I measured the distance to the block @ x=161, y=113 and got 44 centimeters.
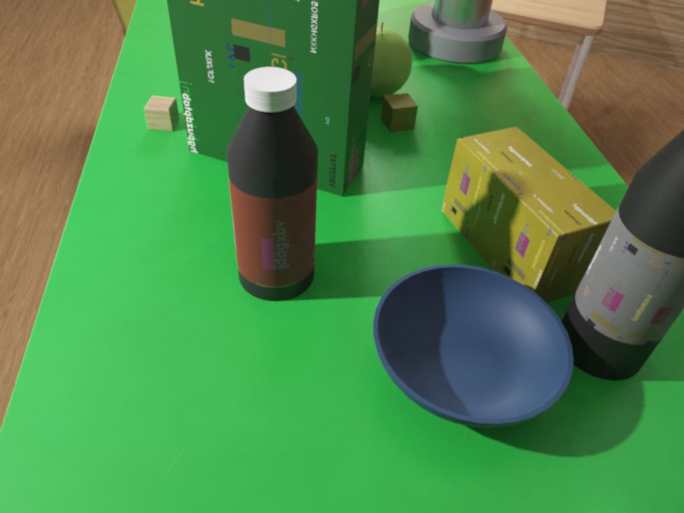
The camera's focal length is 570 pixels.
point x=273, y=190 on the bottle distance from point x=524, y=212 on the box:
14 centimeters
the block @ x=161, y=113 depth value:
44 centimeters
